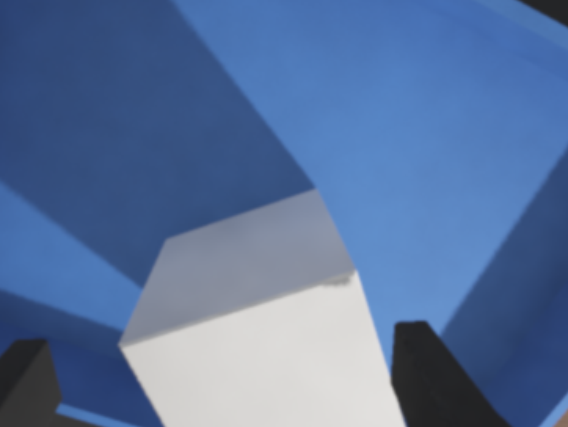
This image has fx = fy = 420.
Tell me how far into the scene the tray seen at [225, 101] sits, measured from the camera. about 14.7 cm
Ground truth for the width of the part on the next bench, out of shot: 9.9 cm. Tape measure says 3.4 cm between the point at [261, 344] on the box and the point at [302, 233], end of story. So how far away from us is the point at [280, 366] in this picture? about 10.1 cm
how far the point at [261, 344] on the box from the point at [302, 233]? 3.4 cm
